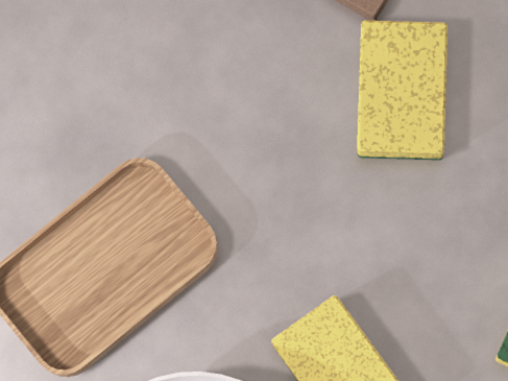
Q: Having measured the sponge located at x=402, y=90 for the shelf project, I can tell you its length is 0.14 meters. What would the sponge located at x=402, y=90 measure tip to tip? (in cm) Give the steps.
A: Actual size ~ 14.0 cm, as given
No estimate is needed, so the answer is 14.0 cm.
